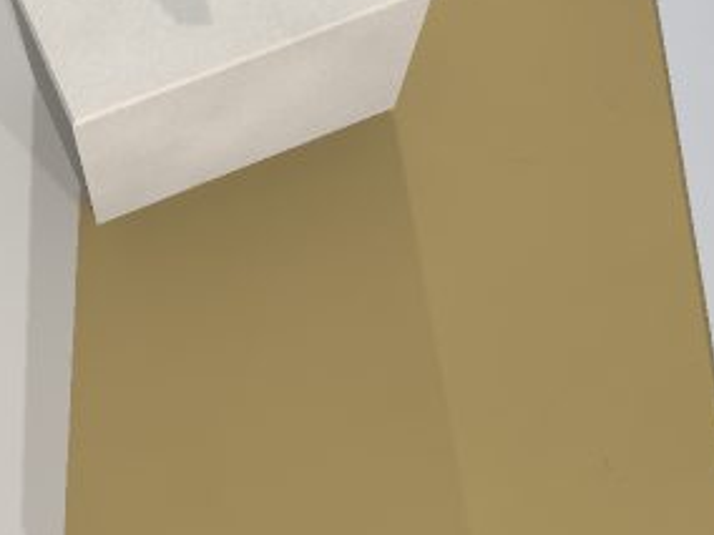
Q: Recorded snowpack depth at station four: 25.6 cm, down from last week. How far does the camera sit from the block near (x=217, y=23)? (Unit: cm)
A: 18.9 cm
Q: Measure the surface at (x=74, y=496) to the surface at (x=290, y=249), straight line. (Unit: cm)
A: 6.6 cm
